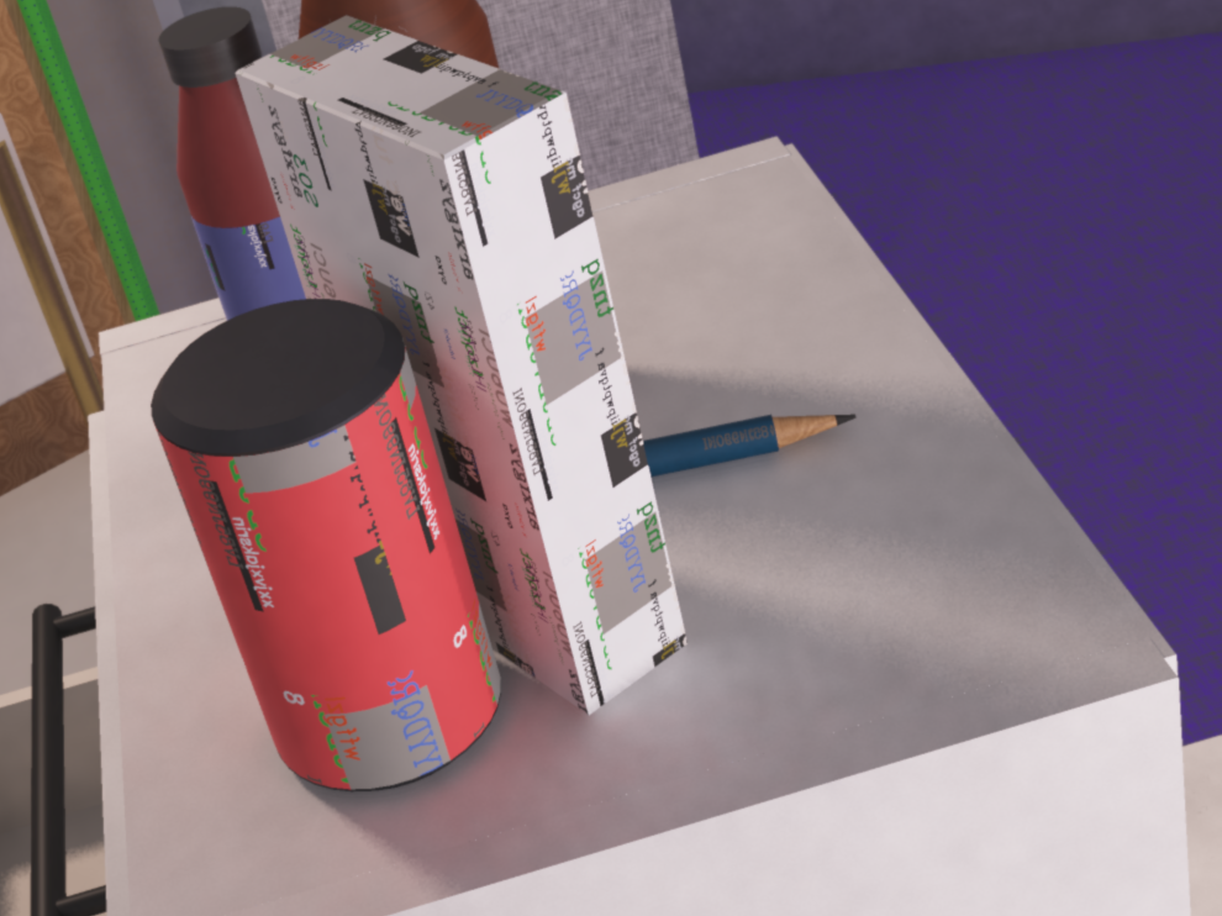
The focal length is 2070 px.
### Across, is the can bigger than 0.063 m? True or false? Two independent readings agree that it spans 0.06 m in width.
False.

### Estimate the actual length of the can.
About 0.124 m.

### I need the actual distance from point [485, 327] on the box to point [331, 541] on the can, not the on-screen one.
About 0.062 m.

